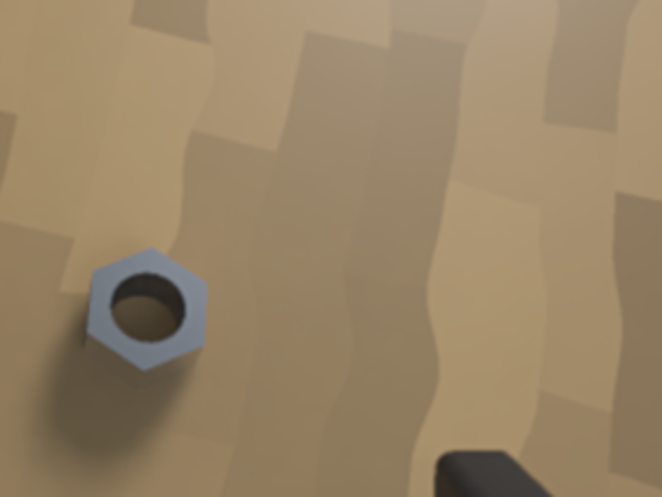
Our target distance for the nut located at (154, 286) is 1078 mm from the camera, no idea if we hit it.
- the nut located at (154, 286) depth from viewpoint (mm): 272
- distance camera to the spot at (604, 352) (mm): 302
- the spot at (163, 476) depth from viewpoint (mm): 261
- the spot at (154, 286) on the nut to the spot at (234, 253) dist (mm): 25
